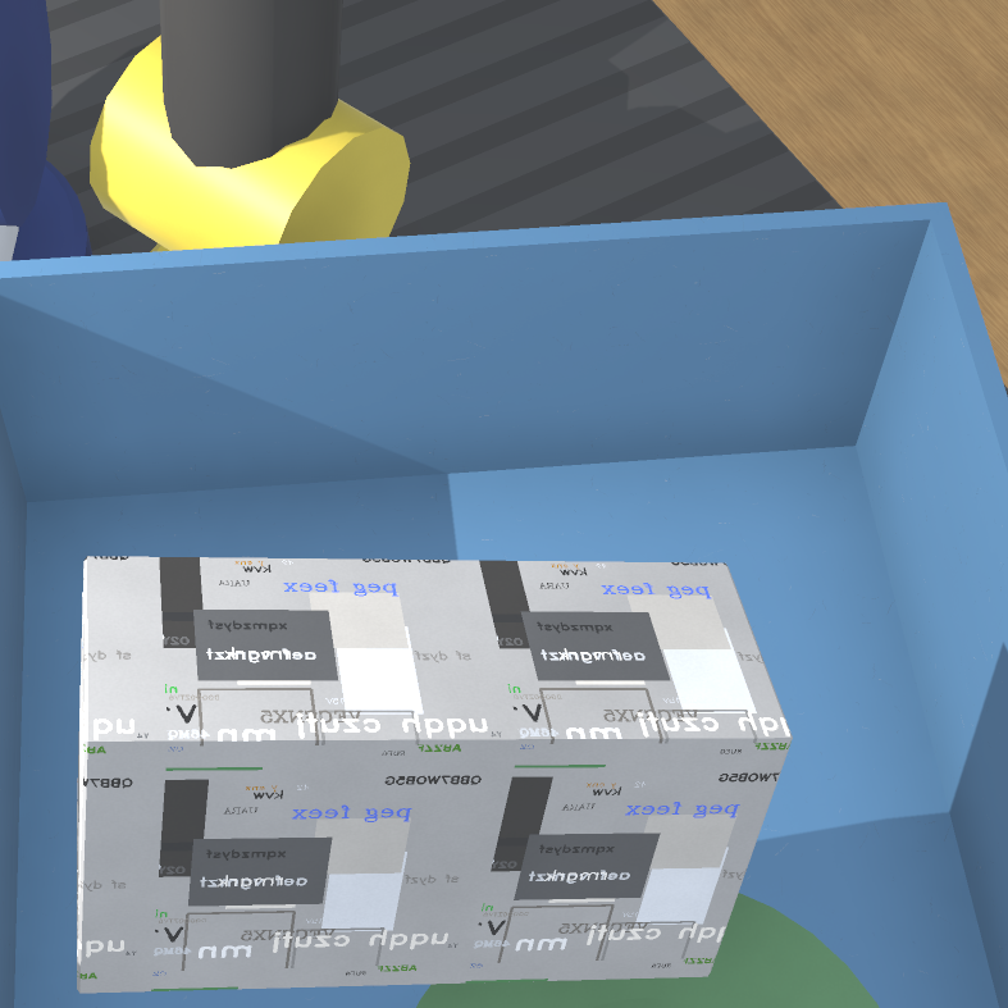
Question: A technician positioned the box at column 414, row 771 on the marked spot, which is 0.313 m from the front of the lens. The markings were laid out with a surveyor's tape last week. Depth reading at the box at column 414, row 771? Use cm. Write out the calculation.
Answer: Distance from the camera ≈ 31.3 cm, as given
Answer: 31.3 cm
